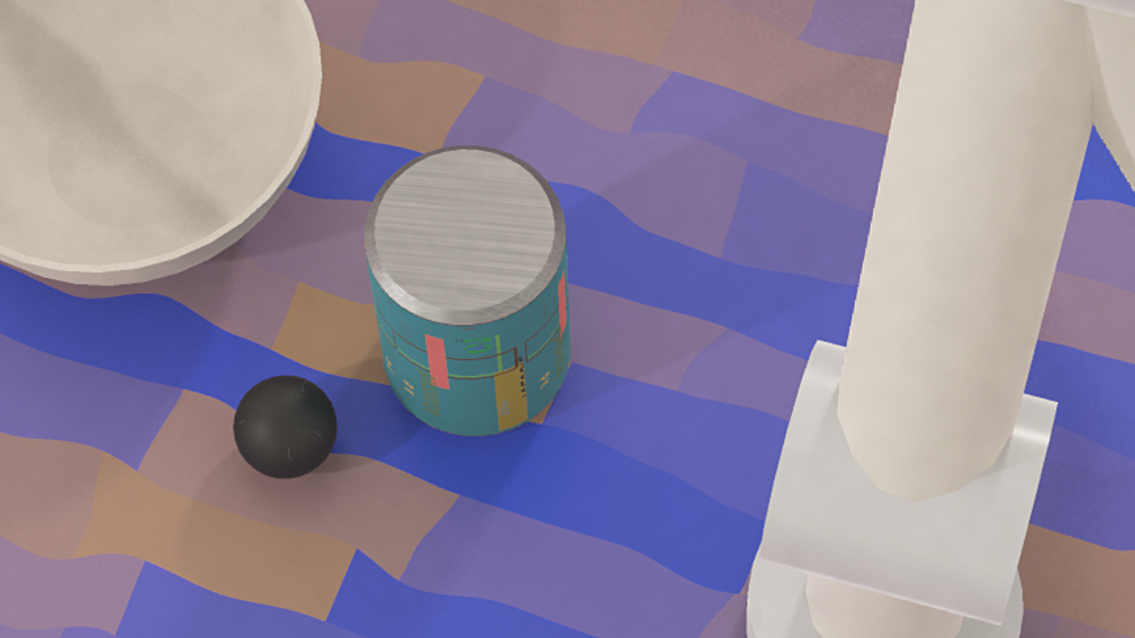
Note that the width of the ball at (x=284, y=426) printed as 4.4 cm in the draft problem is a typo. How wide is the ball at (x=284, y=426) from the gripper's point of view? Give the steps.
Depth ~ 123.3 cm
Edge pixels: (248, 463), (321, 390)
Apparent size = sqrt((321 - 248)**2 + (463 - 390)**2) = 103 px
Focal length ~ 3230 px
True size = depth * apparent size / focal length = 123.3 * 103 / 3230 = 3.9 cm
